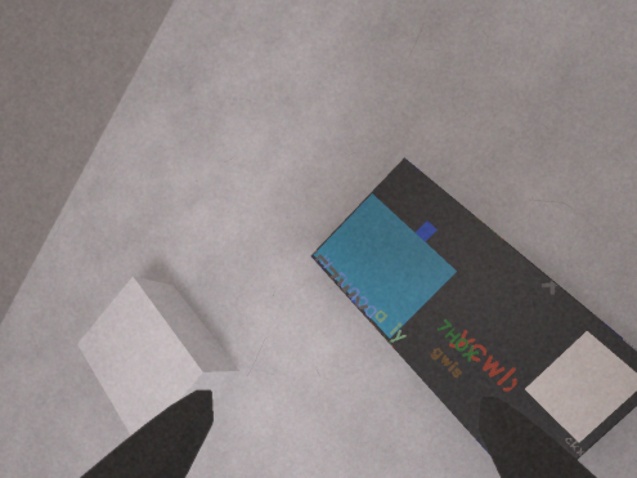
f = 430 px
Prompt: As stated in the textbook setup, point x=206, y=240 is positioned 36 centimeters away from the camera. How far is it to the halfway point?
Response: 18 centimeters

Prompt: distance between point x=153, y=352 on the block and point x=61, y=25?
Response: 221.9 centimeters

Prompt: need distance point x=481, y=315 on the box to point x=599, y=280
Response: 7.1 centimeters

